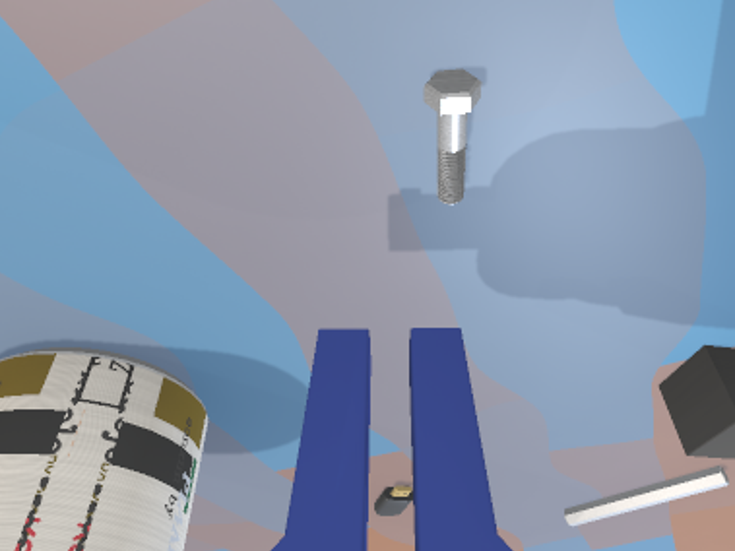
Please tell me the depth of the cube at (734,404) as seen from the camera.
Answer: 6.5 inches
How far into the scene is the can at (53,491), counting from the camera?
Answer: 5.8 inches
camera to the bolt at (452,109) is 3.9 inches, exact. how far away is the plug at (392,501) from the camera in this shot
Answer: 10.1 inches
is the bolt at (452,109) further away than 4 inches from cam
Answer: no
